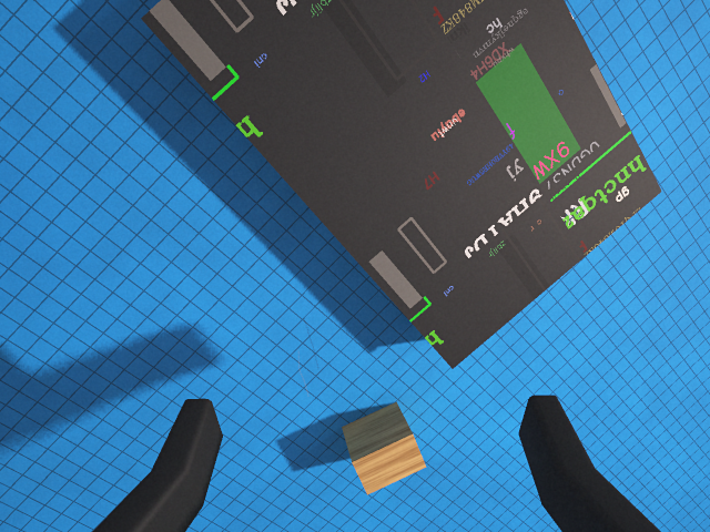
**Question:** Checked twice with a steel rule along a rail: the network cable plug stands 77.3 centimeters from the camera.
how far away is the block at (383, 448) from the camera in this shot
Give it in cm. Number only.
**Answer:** 20.8

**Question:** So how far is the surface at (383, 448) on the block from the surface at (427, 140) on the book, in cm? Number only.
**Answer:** 13.7

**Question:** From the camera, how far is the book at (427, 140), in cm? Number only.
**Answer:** 17.1

